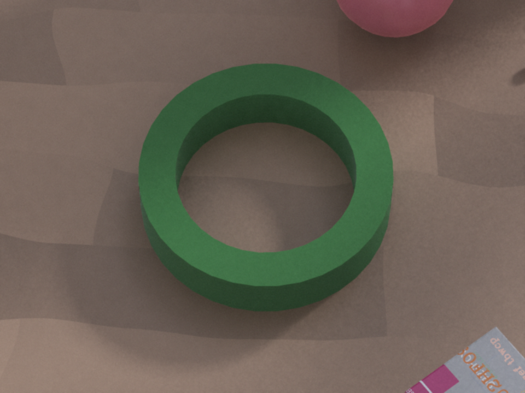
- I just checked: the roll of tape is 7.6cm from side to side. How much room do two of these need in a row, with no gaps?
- 15.2cm
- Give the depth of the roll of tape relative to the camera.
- 70.8cm
